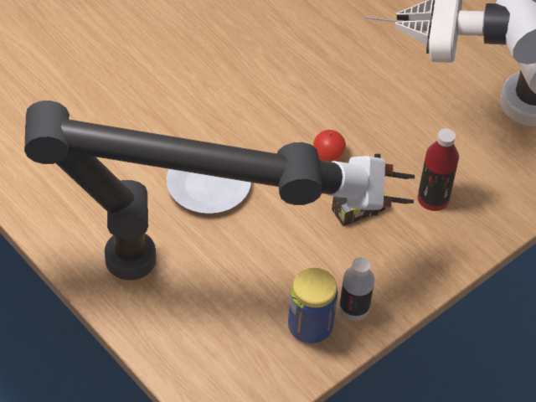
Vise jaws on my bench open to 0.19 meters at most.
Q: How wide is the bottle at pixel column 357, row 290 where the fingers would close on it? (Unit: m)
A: It measures about 0.05 meters.
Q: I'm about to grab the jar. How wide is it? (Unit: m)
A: 0.07 meters
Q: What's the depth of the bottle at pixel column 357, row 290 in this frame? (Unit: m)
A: The bottle at pixel column 357, row 290 sits about 2.4 meters away.
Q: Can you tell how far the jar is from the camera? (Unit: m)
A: Roughly 2.35 meters from the viewpoint.
